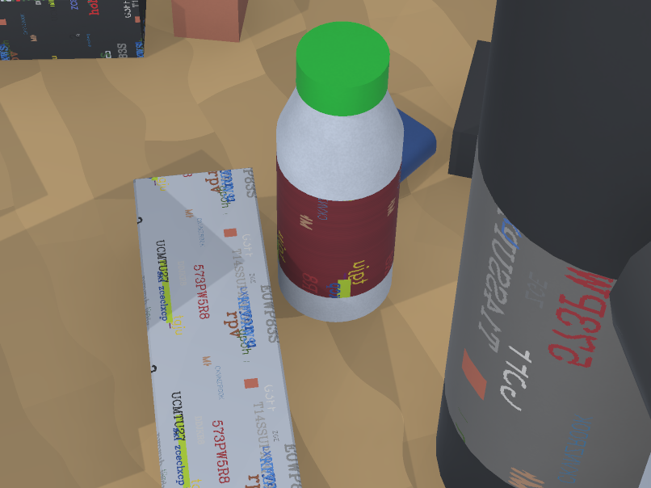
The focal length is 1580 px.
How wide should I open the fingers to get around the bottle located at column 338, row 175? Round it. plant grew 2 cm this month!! I'd say 4 cm.
